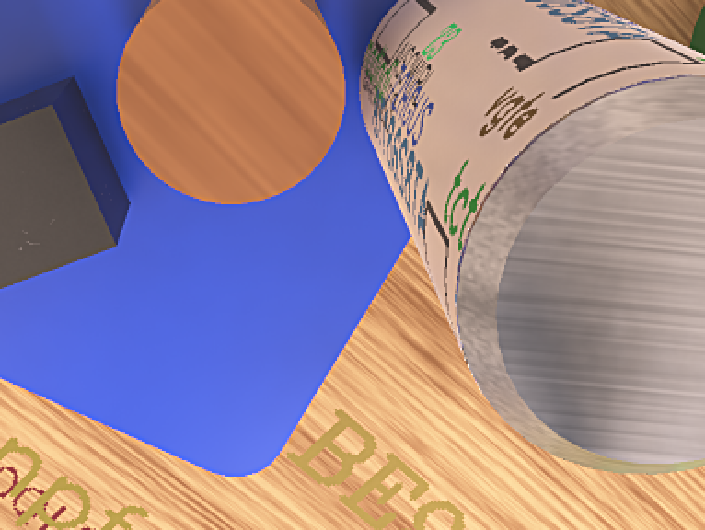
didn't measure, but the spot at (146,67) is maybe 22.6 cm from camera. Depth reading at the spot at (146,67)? 20.9 cm.
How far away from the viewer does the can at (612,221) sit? 13.2 cm.
